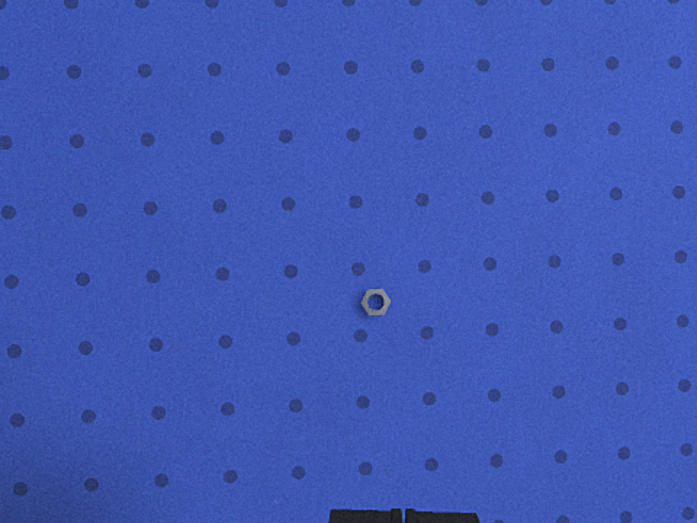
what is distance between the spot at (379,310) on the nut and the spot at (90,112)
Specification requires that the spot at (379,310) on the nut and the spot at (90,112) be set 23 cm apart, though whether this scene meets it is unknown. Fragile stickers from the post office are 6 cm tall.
A straight line from the spot at (379,310) on the nut to the spot at (90,112) would be 21.2 cm long.
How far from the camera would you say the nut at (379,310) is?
The nut at (379,310) sits 43.1 cm from the camera.
